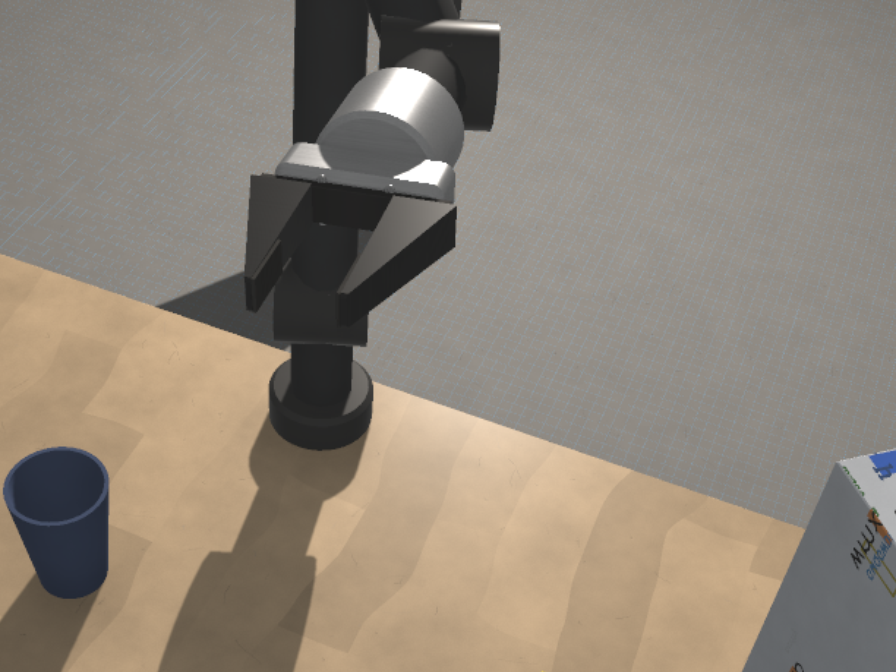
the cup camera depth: 36.3 in.
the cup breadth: 2.3 in.
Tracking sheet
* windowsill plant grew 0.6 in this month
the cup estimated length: 4.1 in.
